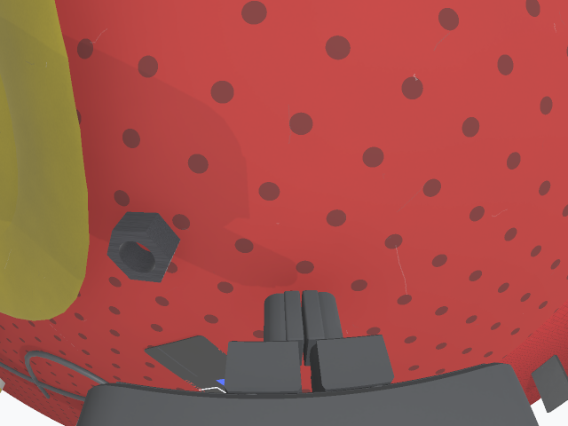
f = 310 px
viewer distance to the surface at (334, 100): 9.1 centimeters
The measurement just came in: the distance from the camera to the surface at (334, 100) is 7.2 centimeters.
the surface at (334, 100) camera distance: 7.2 centimeters
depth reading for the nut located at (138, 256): 9.6 centimeters
